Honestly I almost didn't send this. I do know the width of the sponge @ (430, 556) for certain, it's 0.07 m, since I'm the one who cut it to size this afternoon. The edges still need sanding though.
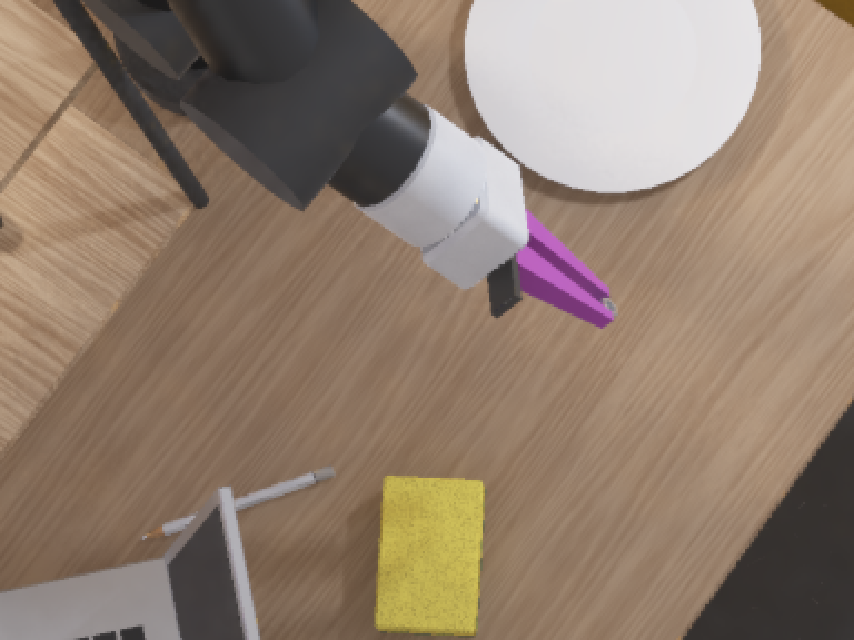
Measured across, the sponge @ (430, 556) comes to 0.07 m.
